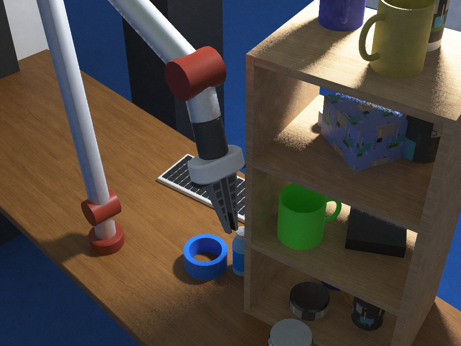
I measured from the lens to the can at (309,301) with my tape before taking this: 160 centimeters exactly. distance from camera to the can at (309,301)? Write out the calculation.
Depth = 160.0 cm, as given
So the depth is 160.0 cm.
